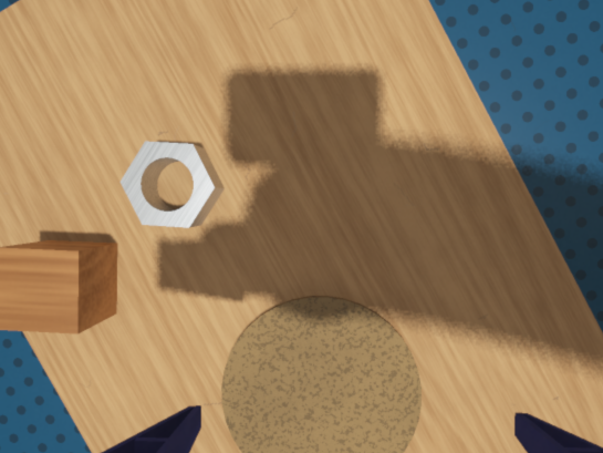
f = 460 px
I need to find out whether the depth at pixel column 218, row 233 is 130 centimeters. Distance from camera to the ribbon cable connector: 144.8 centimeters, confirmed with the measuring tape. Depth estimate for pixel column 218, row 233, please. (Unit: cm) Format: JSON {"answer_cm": 23.4}
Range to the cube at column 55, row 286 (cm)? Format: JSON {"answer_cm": 20.2}
